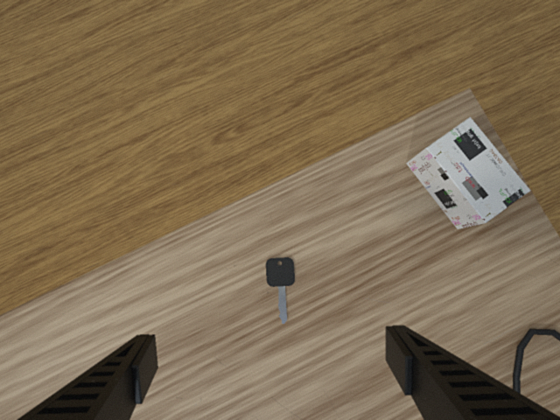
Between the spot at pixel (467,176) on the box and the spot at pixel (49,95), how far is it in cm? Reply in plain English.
The spot at pixel (467,176) on the box and the spot at pixel (49,95) are 114.6 centimetres apart.
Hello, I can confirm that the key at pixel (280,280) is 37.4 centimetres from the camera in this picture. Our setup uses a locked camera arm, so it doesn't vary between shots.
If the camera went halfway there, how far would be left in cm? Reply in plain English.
Going by the figure you gave, it's 18.7 centimetres.
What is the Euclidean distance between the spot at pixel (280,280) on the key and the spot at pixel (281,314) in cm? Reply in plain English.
Going straight from the spot at pixel (280,280) on the key to the spot at pixel (281,314) covers 3 centimetres.
